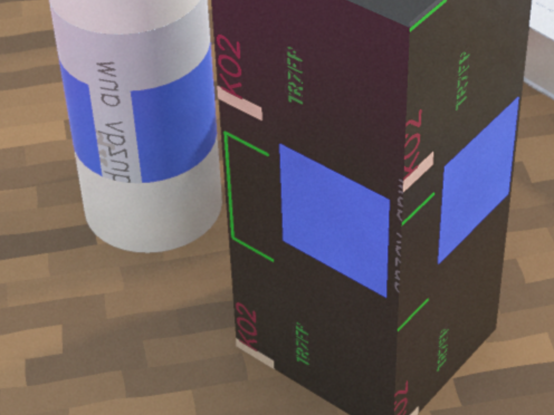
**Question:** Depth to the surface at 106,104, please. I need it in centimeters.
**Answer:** 56

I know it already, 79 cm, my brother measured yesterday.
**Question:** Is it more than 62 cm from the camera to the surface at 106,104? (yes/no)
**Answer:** yes

